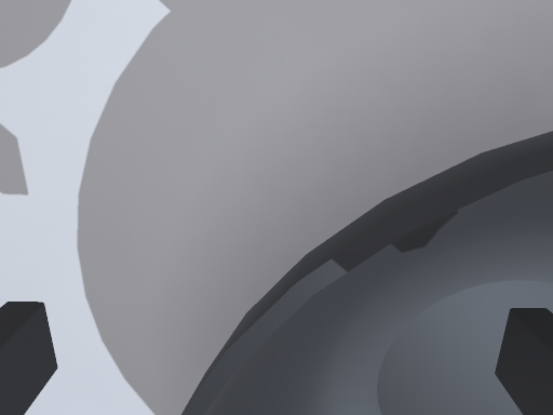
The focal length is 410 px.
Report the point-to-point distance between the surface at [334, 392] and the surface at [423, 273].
1.9 inches.
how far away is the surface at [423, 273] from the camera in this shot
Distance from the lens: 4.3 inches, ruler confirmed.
4.3 inches.
